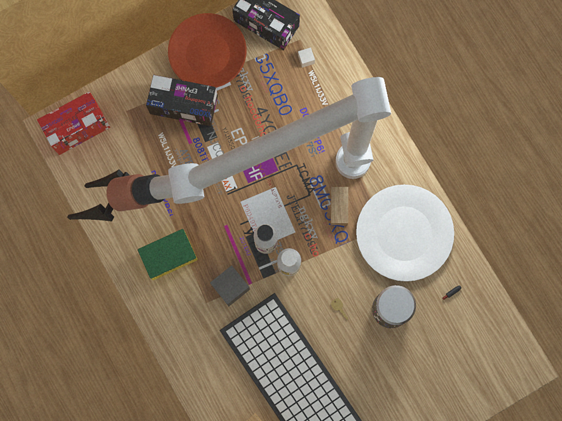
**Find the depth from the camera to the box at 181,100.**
roughly 2.13 m

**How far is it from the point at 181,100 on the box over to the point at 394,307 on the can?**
roughly 0.58 m

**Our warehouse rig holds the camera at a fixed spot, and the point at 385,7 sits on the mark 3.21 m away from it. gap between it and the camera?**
3.21 m

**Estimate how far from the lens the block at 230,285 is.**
roughly 2.09 m

